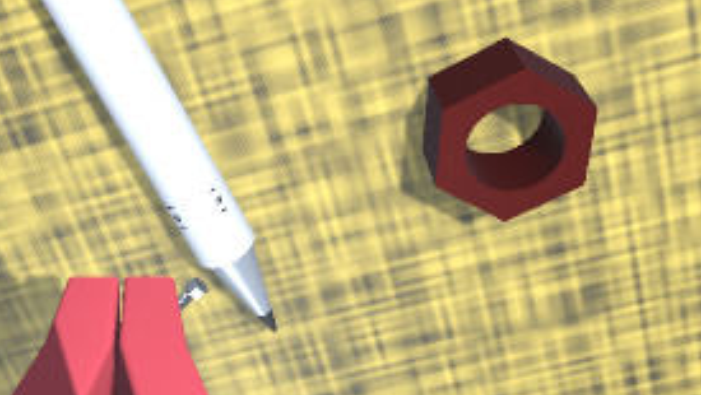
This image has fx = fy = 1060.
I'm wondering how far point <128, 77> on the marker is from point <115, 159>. 0.031 m
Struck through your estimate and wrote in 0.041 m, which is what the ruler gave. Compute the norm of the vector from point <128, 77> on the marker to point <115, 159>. 0.041 m
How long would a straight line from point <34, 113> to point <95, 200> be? 0.034 m
